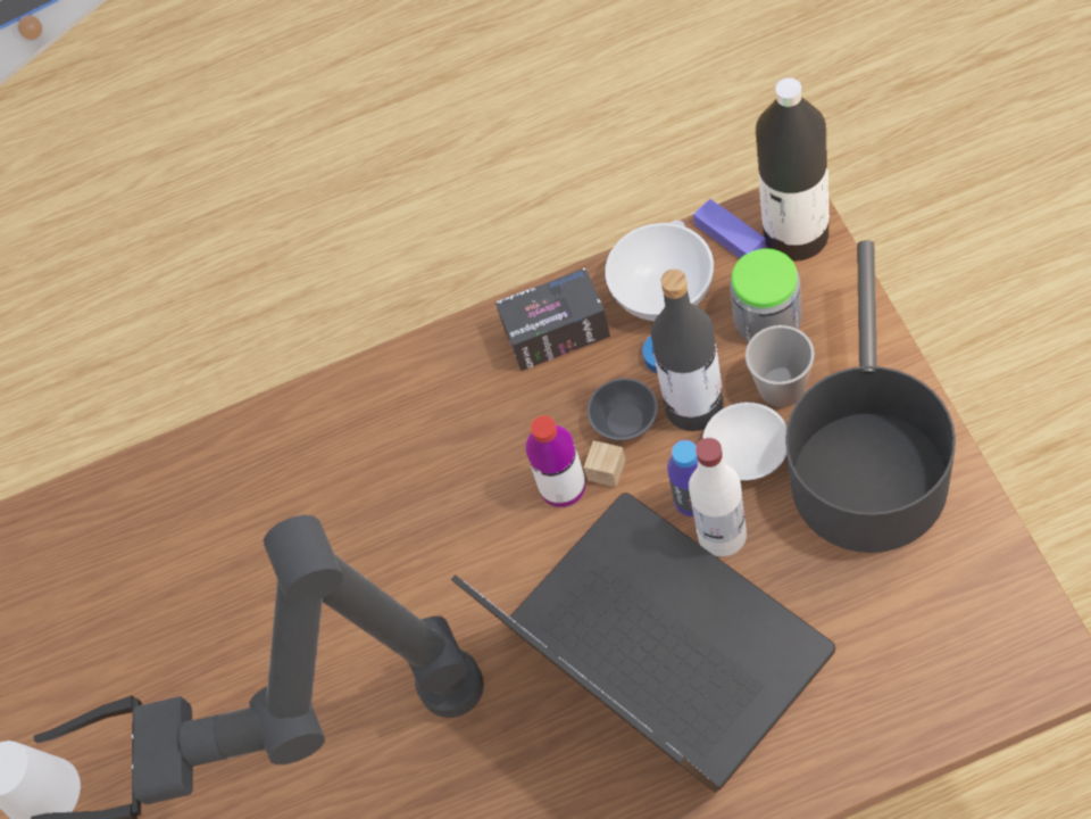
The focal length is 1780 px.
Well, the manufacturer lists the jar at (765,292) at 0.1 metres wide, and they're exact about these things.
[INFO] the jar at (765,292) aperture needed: 0.1 metres.
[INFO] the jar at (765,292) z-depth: 2.61 metres.
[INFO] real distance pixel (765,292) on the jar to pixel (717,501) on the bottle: 0.37 metres.
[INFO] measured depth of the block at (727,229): 2.79 metres.
